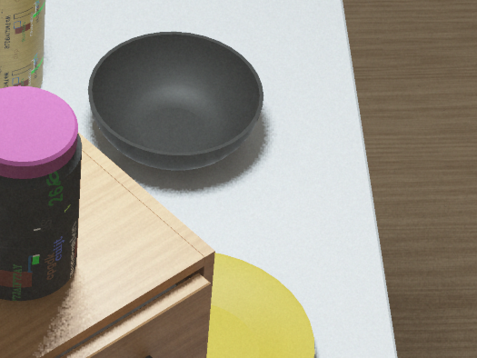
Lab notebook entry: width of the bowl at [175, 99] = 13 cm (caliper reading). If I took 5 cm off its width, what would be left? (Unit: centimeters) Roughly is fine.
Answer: 8 cm.
